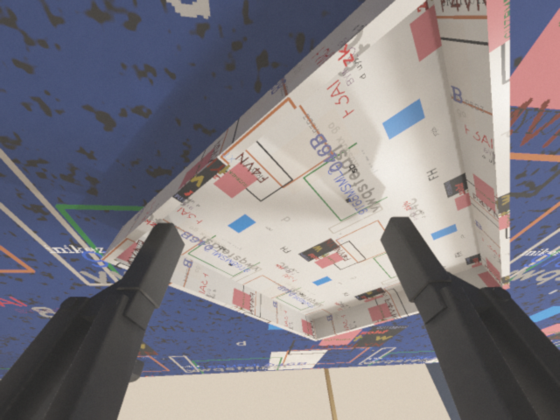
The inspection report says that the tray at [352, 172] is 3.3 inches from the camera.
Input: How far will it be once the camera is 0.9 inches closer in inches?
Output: 2.4 inches
